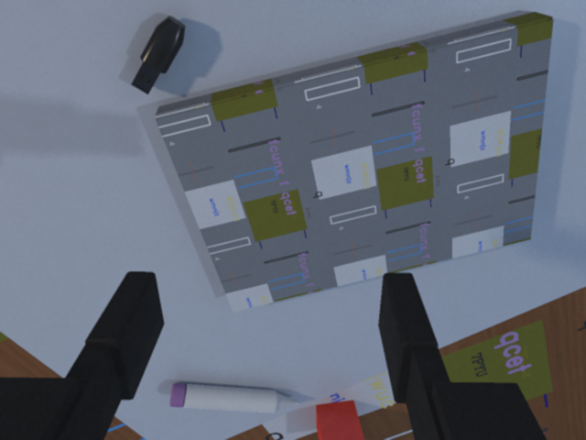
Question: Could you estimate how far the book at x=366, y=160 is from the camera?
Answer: approximately 22.4 centimeters

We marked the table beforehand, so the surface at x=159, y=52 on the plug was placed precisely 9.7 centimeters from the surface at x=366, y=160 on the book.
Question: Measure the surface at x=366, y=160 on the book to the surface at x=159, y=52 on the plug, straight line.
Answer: 9.7 centimeters

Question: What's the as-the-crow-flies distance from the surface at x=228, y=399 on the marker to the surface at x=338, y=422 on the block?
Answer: approximately 7.9 centimeters

